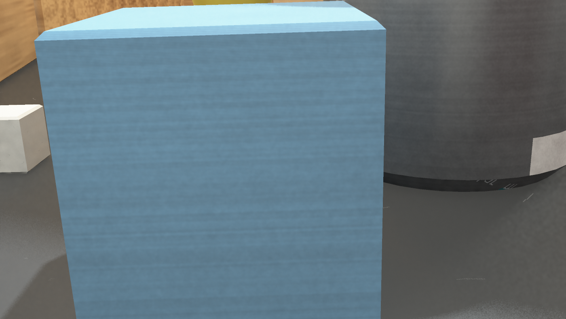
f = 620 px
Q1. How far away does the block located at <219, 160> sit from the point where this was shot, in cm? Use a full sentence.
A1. The block located at <219, 160> sits 11.1 cm from the camera.

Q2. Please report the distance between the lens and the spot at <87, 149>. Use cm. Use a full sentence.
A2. Relative to the camera, the spot at <87, 149> sits at a depth of 11 cm.

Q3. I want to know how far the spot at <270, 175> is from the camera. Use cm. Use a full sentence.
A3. The range from the camera to the spot at <270, 175> is 11.2 cm.

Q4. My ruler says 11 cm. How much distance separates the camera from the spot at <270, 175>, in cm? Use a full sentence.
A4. Relative to the camera, the spot at <270, 175> sits at a depth of 11 cm.

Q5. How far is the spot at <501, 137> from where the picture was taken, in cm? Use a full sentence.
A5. The spot at <501, 137> is at a depth of 17.7 cm.

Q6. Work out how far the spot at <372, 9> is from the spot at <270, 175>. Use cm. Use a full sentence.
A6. The Euclidean distance from the spot at <372, 9> to the spot at <270, 175> measures 8.7 cm.

